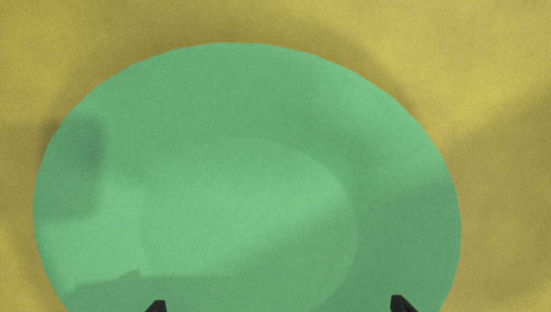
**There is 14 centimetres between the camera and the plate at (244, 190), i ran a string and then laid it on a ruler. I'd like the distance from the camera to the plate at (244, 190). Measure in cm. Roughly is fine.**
14 centimetres

